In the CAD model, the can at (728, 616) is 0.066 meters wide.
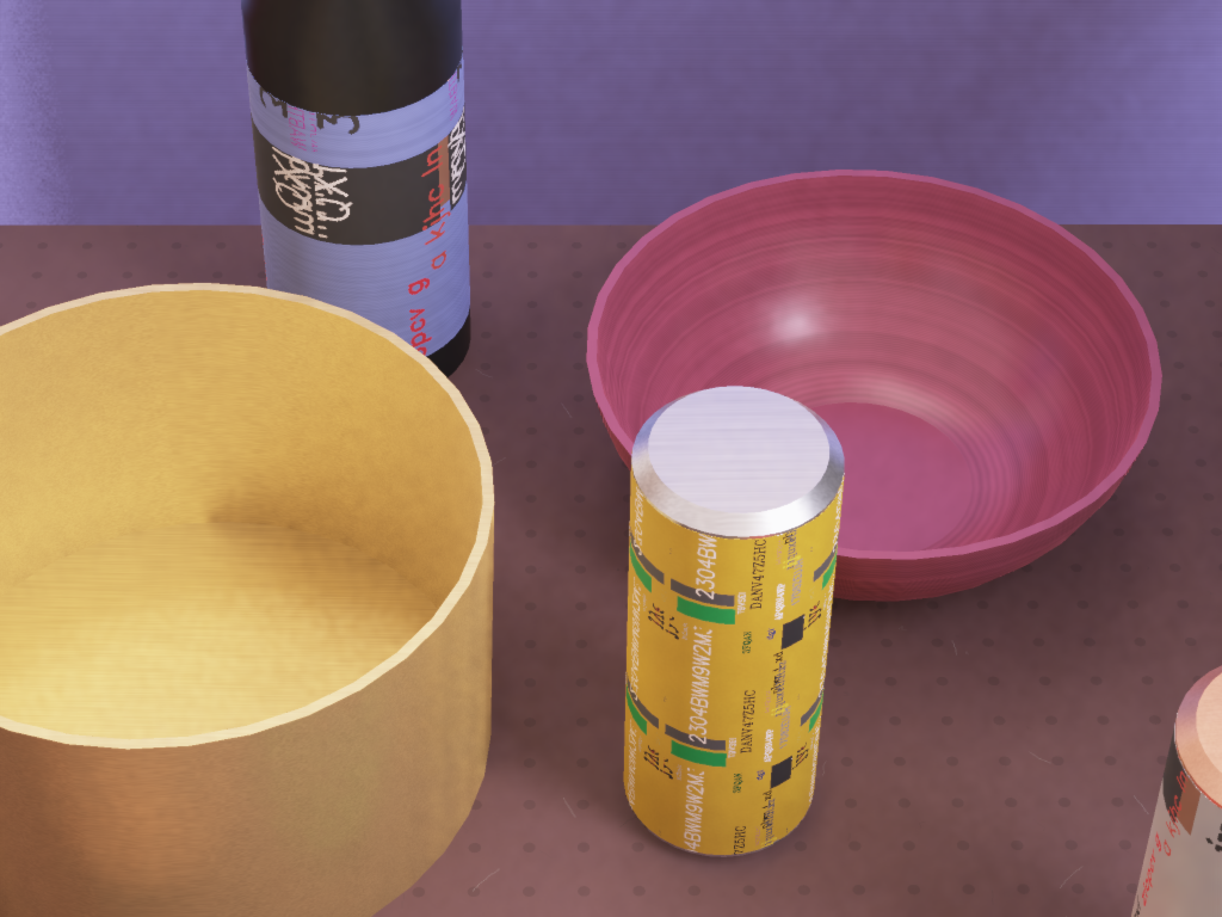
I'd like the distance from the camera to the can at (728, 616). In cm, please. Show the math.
Real size = 6.6 cm (your figure)
Edges: (627, 617), (829, 625)
Apparent size = sqrt((829 - 627)^2 + (625 - 617)^2) = 202 px
Focal length: about 2920 px
Depth = focal length * real size / apparent size = 2920 * 6.6 / 202 = 95.4 cm
